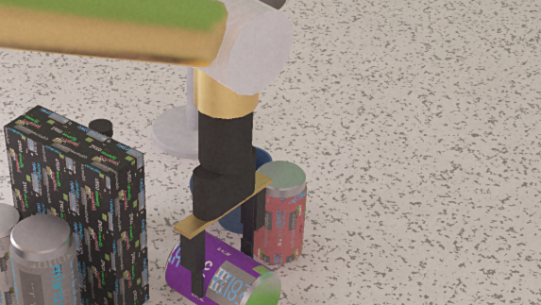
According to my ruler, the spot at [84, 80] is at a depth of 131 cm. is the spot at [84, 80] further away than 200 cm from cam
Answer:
nope
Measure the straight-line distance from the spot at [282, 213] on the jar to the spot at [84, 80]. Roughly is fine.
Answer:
41 cm
